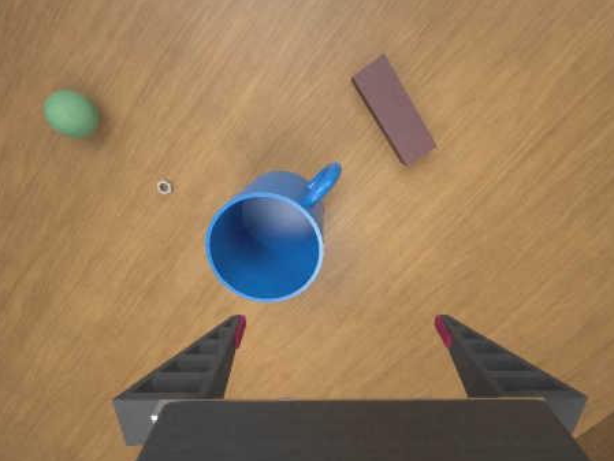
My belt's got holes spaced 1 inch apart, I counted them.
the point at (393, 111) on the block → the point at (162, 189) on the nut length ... 9.2 inches.
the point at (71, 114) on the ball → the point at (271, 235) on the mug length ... 7.8 inches.
